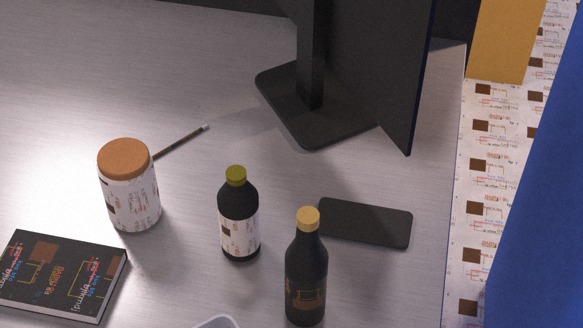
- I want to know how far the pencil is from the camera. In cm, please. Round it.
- 143 centimeters
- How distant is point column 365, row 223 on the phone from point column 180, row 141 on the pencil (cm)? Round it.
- 36 centimeters
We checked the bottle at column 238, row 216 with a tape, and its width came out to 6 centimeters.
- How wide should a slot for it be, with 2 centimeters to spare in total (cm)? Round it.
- 8 centimeters
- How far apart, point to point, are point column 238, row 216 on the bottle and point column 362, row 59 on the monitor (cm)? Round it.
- 32 centimeters
